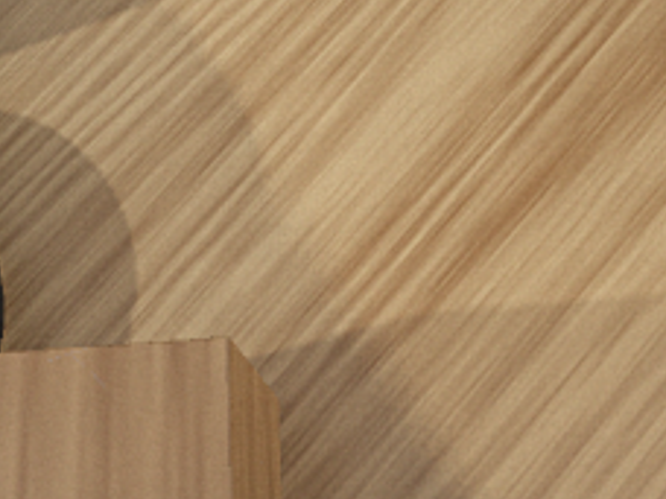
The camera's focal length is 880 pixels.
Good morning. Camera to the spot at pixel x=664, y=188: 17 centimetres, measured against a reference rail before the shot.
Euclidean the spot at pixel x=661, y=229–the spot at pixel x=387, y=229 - 5.1 centimetres.
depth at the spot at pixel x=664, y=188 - 17 centimetres.
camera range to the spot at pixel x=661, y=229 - 16.7 centimetres.
